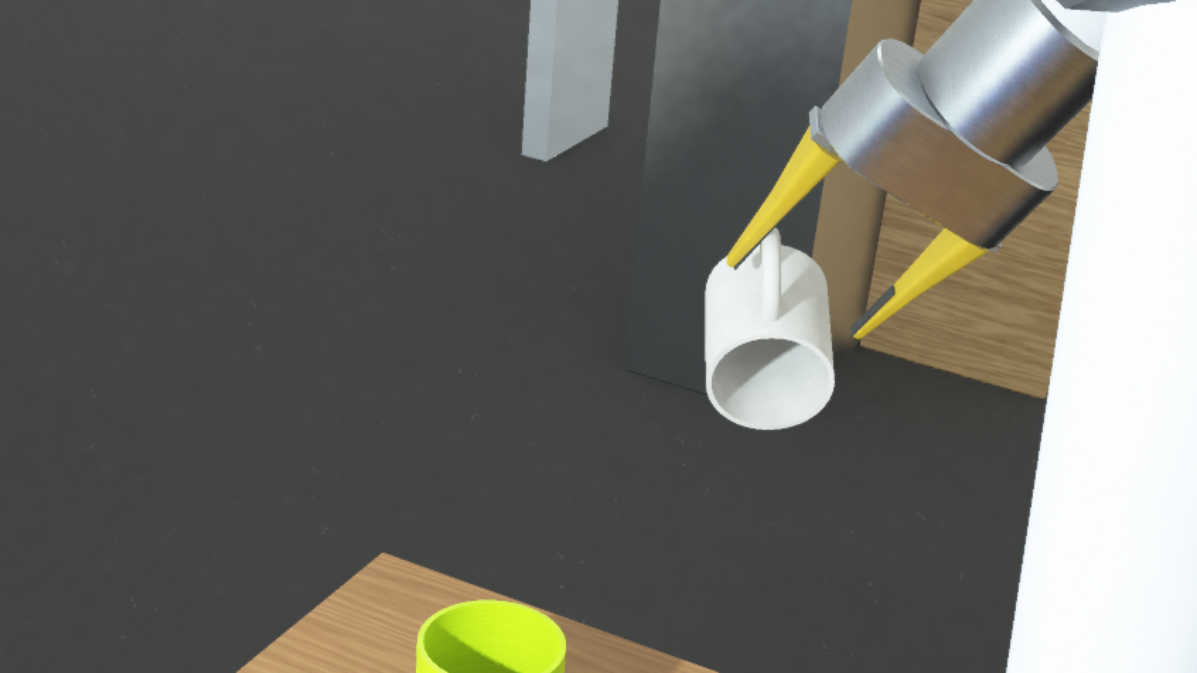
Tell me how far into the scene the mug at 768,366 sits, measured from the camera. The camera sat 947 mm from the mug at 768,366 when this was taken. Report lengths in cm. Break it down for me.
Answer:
Distance from the camera ≈ 94.7 cm, as given
So the depth is 94.7 cm.
